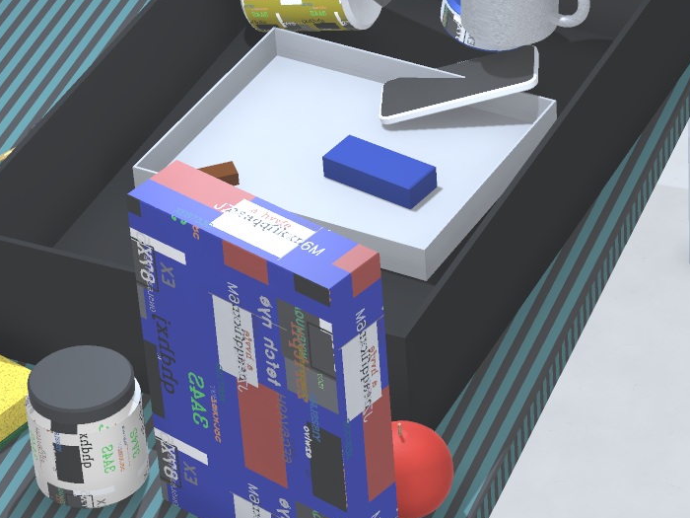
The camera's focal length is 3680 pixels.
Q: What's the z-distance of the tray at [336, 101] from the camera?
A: 10.5 feet
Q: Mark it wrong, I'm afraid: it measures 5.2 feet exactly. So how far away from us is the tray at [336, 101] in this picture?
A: 5.2 feet
